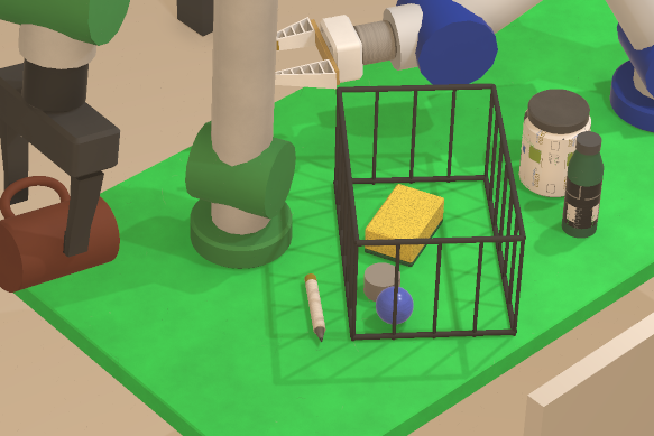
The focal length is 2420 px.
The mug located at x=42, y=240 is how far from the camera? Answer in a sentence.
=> Its depth is about 2.3 meters.
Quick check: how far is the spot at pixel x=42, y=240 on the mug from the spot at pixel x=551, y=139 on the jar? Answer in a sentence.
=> It comes to 0.83 meters.
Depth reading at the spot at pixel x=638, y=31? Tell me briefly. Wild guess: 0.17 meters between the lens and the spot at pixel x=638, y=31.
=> Close to 3.01 meters.
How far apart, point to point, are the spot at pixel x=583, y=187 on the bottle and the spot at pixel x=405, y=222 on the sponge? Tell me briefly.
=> Around 0.22 meters.
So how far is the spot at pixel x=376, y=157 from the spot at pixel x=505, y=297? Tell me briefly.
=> approx 0.26 meters
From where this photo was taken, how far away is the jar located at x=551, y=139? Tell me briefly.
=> About 2.92 meters.
